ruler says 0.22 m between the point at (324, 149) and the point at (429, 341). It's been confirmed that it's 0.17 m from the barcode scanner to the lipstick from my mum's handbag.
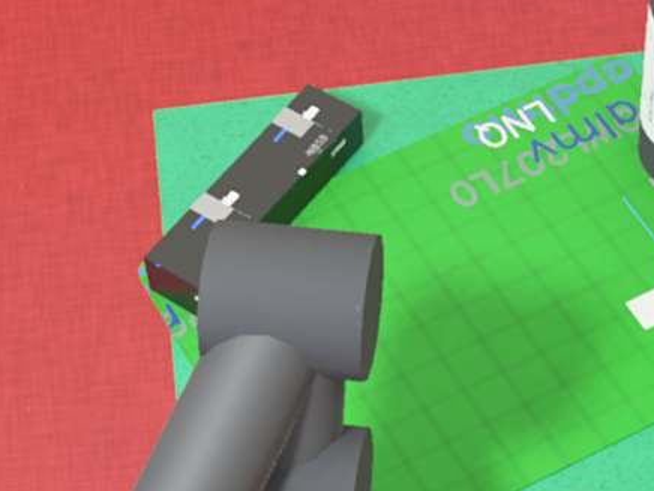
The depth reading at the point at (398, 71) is 3.73 m.
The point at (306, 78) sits 3.74 m from the camera.
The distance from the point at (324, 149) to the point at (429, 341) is 0.22 m.
